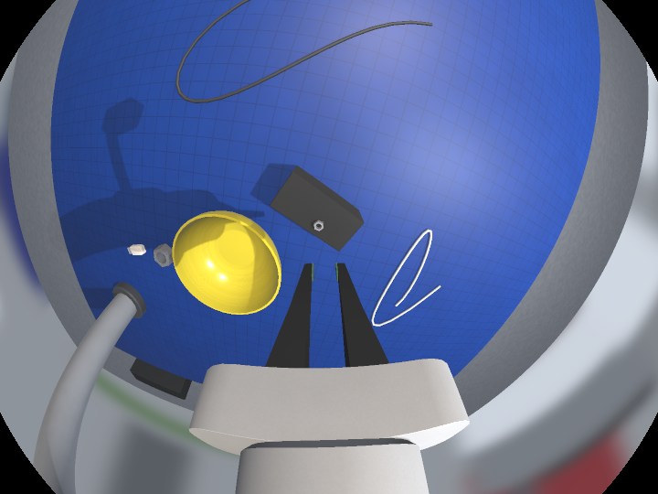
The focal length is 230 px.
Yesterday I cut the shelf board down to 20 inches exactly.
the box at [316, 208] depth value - 9 inches
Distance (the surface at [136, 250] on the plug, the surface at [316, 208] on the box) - 13 inches
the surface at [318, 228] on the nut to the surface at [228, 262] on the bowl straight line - 6 inches
